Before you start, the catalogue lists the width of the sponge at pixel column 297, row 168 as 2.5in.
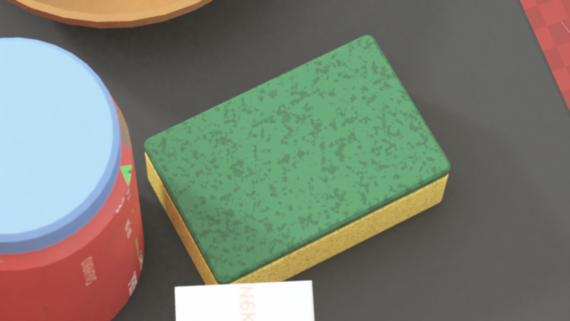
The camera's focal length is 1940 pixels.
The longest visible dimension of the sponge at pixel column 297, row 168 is 3.6in.
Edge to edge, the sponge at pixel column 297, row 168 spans 2.5in.
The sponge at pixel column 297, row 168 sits 25.6in from the camera.
